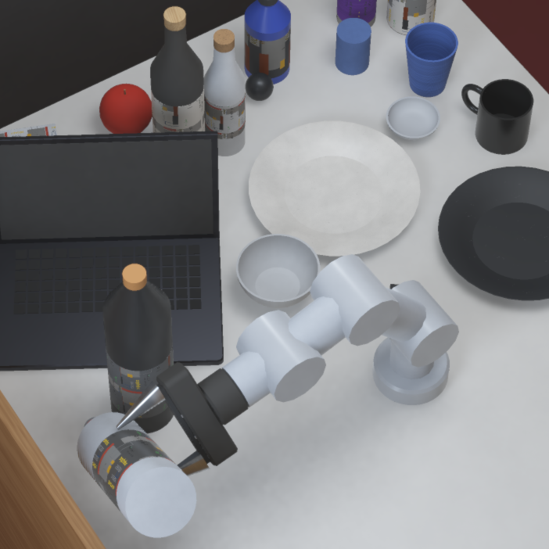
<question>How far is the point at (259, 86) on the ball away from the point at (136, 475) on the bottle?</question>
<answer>A string stretched from the point at (259, 86) on the ball to the point at (136, 475) on the bottle would measure 2.9 ft.</answer>
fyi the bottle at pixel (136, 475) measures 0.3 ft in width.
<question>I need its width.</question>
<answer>Measured across, the bottle at pixel (136, 475) comes to 0.3 ft.</answer>
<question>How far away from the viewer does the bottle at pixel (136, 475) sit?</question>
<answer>The depth of the bottle at pixel (136, 475) is 9.4 ft.</answer>
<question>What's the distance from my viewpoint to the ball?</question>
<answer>The ball has a depth from the camera of 11.8 ft.</answer>
